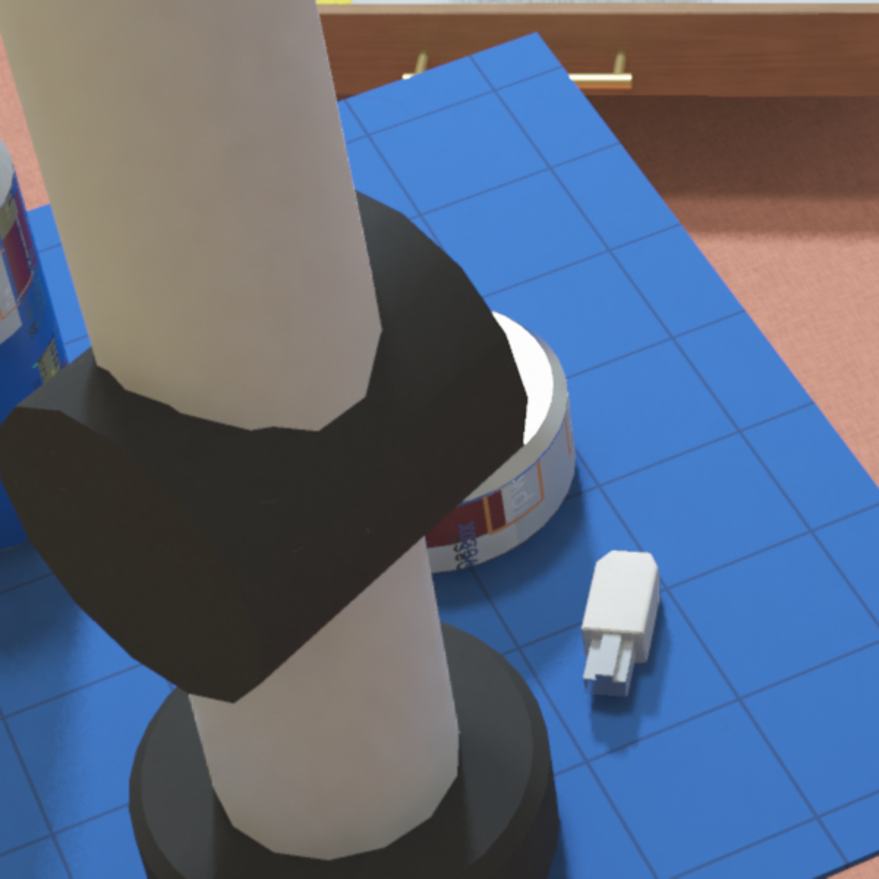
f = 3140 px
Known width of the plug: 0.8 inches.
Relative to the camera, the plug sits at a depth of 36.5 inches.
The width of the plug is 0.8 inches.
